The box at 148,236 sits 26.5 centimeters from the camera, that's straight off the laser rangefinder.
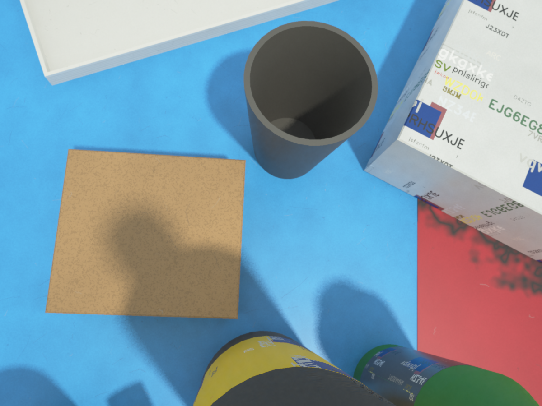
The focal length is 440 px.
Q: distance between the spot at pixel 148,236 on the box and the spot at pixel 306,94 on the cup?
Straight line: 14.6 centimeters.
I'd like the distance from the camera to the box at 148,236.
The answer is 26.5 centimeters.
